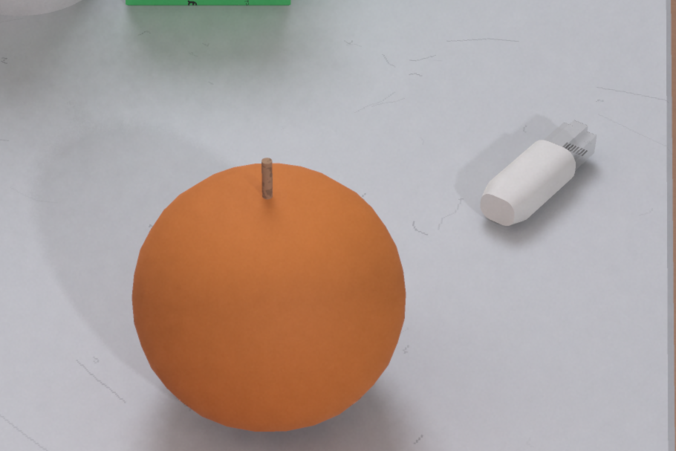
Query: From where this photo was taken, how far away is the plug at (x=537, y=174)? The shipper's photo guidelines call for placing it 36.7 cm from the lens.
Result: Close to 46.5 cm.
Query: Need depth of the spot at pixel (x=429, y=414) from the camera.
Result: I'd say 40.3 cm.
